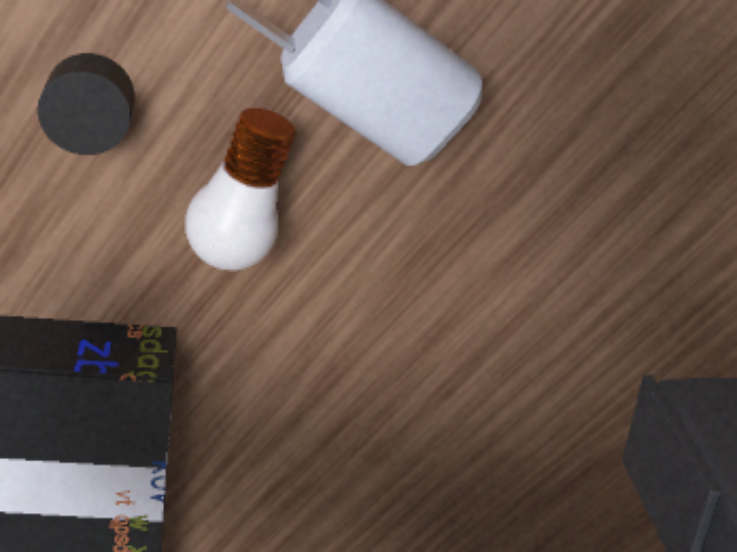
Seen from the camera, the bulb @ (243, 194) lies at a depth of 214 mm.
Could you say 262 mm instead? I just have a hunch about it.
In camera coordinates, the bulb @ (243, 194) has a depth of 214 mm.
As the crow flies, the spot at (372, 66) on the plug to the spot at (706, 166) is 97 mm.
